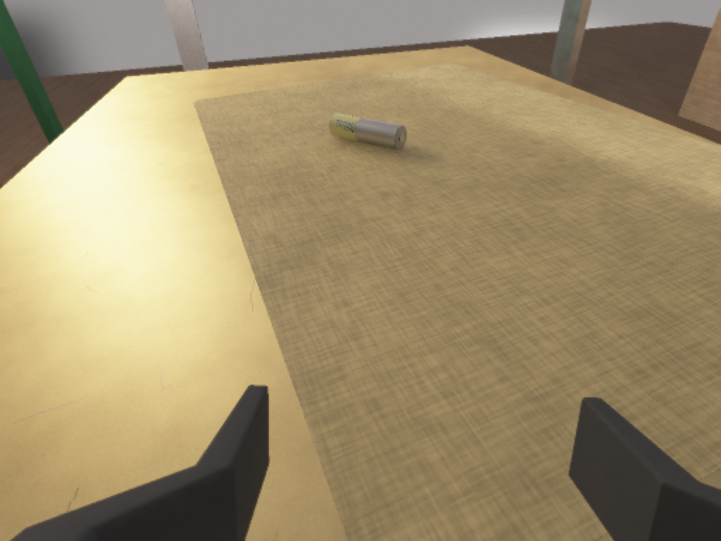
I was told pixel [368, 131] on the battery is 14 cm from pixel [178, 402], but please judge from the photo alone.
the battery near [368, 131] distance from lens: 33 cm
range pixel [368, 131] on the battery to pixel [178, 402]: 25 cm
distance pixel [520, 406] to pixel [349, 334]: 7 cm
